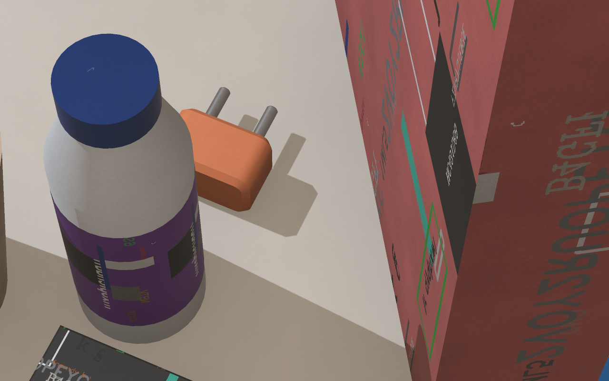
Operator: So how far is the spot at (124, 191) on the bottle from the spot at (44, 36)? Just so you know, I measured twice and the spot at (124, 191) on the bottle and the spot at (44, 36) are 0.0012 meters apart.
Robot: That 0.0012 meters doesn't fit this picture. I'd estimate 0.17 meters.
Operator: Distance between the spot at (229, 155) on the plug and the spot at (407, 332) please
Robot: roughly 0.09 meters
